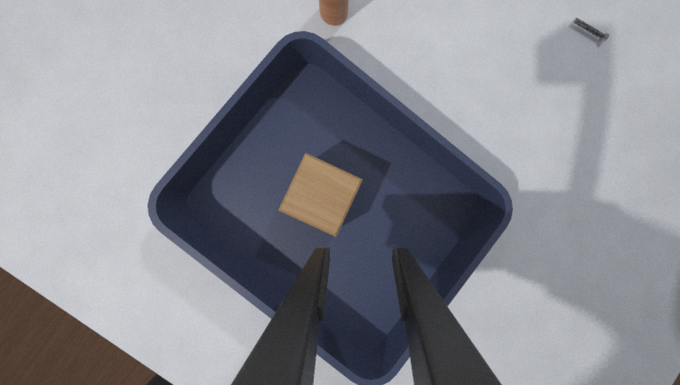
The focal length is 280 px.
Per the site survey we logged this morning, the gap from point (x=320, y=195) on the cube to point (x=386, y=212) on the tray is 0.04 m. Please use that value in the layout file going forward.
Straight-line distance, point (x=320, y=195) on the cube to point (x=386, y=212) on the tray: 0.04 m.
